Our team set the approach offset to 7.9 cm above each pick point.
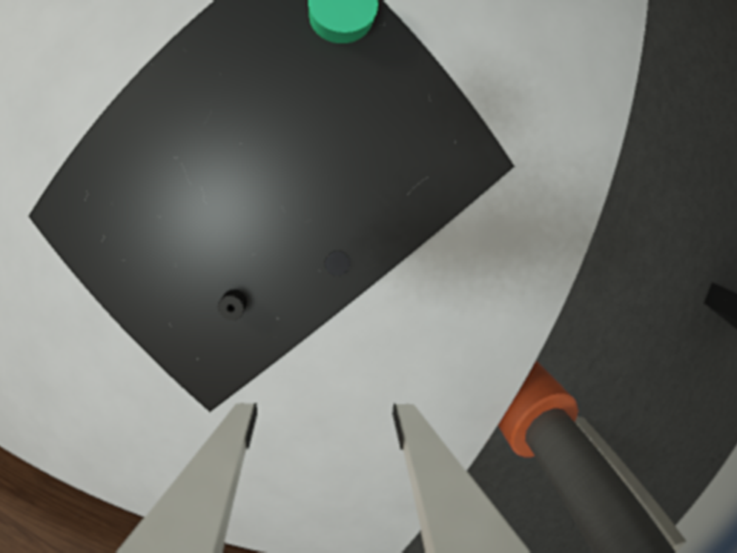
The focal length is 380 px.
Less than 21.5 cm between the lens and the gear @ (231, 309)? no
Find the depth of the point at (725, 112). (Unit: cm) 132.4 cm
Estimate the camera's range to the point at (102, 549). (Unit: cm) 35.7 cm
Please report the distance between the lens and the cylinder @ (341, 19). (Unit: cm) 23.4 cm
